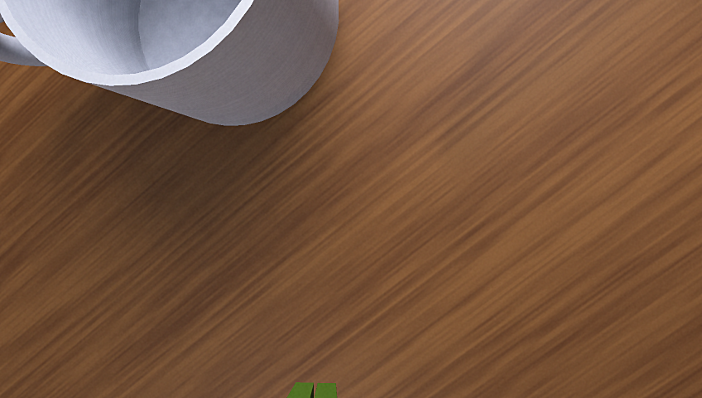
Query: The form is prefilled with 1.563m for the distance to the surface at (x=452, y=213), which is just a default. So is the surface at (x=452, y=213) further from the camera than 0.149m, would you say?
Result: Yep.
